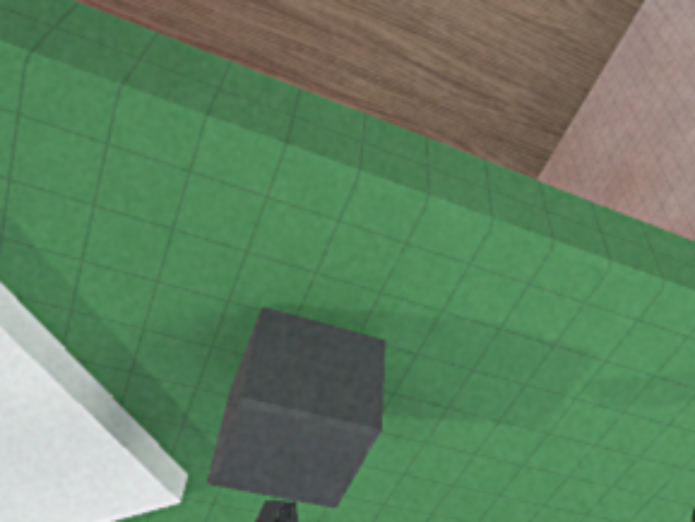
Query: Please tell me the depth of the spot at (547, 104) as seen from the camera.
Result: Roughly 113.8 cm from the viewpoint.
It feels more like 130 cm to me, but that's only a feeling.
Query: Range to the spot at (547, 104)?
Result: Approximately 113.8 cm.
